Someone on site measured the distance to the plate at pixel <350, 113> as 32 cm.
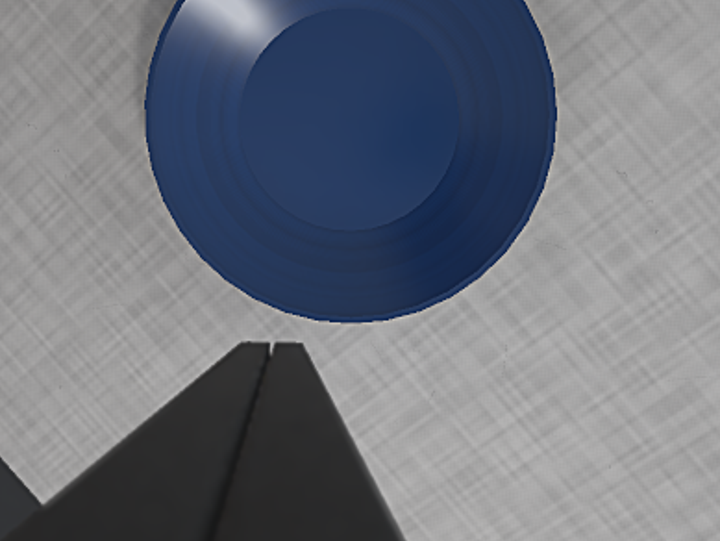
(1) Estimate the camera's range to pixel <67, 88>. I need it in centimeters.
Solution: 33.6 cm.
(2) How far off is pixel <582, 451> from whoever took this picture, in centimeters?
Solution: 35.5 cm.
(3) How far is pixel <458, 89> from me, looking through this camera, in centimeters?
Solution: 31.1 cm.
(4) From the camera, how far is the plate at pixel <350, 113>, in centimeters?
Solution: 32 cm.
